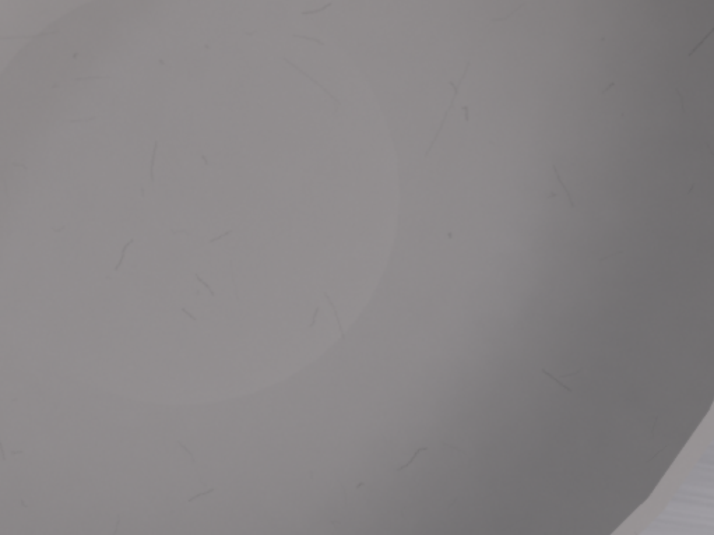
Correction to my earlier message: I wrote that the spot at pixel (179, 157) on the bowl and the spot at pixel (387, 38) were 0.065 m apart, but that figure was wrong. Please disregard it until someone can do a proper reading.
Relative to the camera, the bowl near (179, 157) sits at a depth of 0.406 m.
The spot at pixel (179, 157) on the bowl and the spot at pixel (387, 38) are 0.045 m apart.
